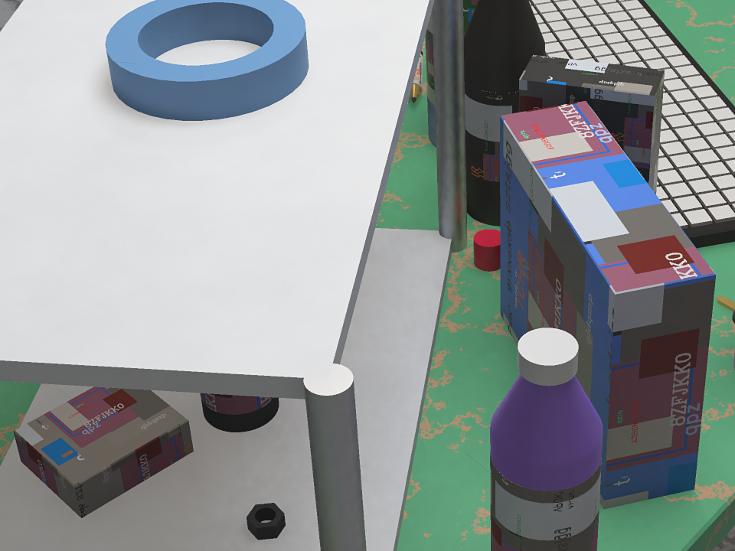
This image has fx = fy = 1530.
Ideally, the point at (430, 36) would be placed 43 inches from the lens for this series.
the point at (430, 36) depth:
47.1 inches
